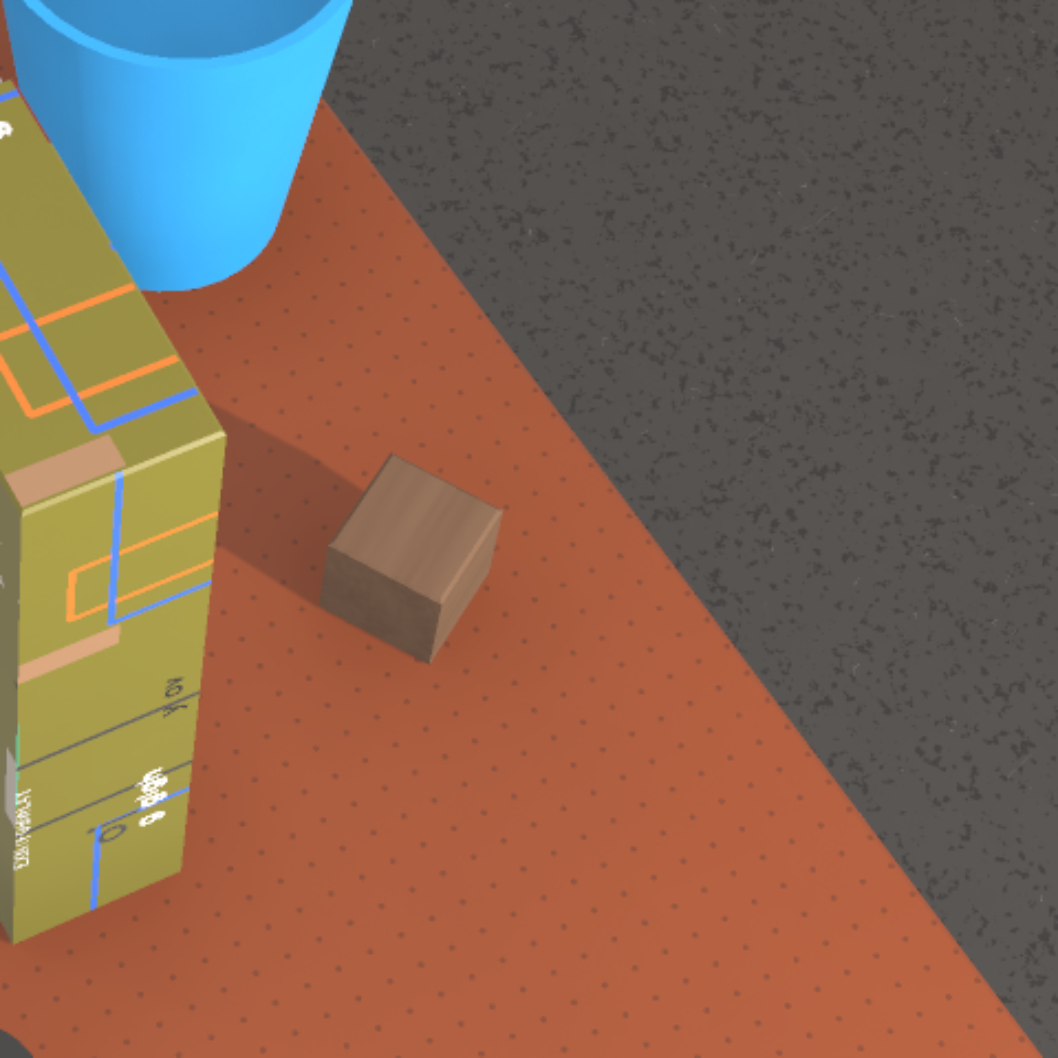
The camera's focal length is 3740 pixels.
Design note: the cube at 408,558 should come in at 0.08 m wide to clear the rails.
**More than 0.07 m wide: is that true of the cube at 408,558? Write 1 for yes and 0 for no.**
0

